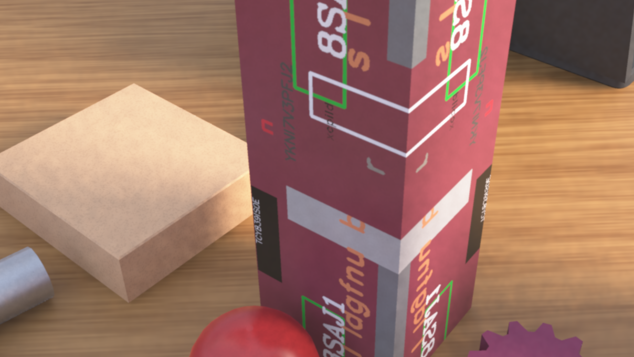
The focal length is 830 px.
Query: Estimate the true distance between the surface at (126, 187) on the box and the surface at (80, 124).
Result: approx. 2.7 in
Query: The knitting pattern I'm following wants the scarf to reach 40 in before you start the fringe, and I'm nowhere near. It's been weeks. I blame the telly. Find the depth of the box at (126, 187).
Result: approx. 16.4 in
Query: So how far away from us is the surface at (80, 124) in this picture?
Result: approx. 18.2 in
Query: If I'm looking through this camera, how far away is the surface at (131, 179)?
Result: approx. 16.6 in
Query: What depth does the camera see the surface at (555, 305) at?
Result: approx. 15.3 in
